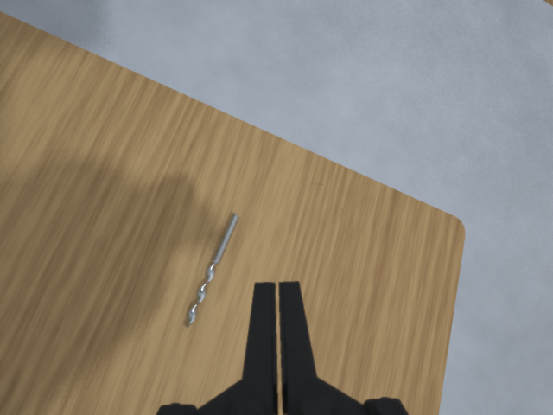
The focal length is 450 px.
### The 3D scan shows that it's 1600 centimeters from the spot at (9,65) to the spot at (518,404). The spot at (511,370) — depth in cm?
28.7 centimeters

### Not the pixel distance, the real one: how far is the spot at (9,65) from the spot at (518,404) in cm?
Roughly 35.6 centimeters. The 1600 centimeters figure must have the wrong number or unit.

